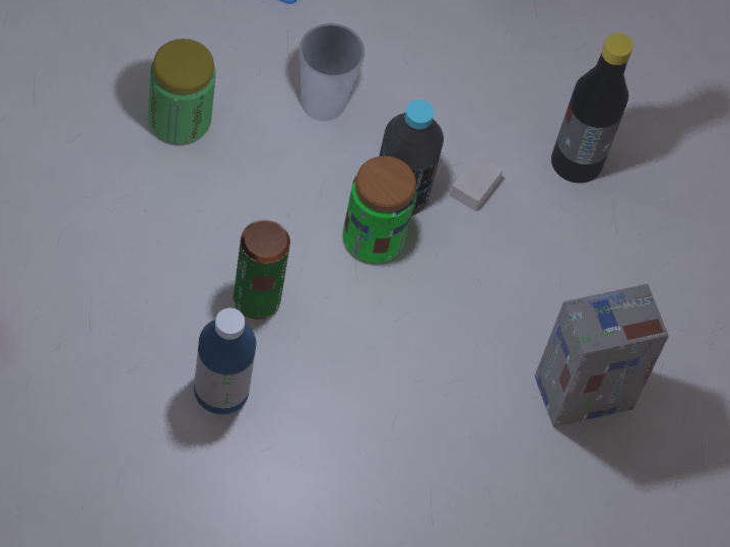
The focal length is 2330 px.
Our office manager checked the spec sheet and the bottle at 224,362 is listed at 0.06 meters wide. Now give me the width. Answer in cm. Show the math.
Physical size = 6.0 cm, as given
No estimate is needed, so the answer is 6.0 cm.
